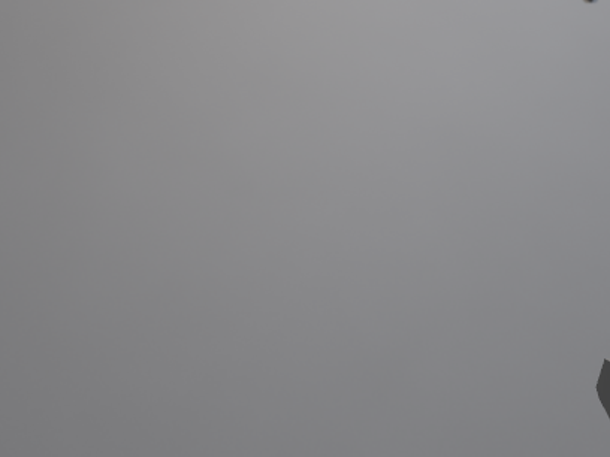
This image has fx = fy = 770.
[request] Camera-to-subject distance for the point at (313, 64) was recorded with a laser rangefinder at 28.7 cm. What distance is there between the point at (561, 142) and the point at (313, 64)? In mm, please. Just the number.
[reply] 94
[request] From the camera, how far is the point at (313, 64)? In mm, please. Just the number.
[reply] 287
